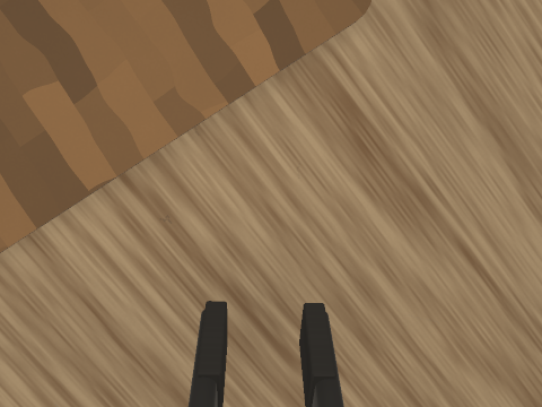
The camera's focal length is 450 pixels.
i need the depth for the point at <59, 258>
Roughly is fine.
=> 0.15 meters.
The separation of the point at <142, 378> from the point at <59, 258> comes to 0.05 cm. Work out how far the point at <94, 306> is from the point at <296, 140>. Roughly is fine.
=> 0.09 meters.
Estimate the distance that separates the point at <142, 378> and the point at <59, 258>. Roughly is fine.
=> It looks closer to 0.05 meters, so I'd double-check that 0.05 cm.
